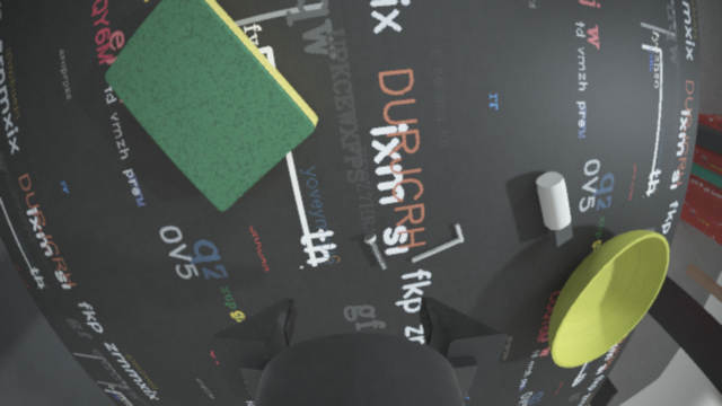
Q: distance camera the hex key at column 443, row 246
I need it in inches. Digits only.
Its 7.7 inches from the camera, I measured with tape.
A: 7.7
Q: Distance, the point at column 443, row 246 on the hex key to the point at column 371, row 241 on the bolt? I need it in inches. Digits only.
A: 1.9
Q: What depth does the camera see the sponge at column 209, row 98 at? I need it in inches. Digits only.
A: 4.8
